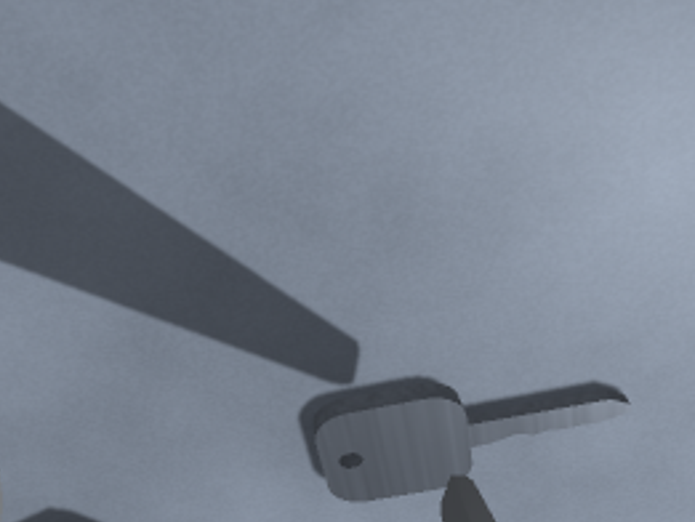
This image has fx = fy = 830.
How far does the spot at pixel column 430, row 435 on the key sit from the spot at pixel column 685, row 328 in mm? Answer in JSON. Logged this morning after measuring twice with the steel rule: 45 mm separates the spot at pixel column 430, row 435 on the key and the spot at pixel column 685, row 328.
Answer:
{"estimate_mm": 45}
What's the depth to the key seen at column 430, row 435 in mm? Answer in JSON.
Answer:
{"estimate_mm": 160}
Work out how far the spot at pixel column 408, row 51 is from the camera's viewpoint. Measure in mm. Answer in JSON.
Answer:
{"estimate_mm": 110}
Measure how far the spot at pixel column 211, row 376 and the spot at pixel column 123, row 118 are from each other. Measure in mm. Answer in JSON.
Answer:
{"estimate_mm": 54}
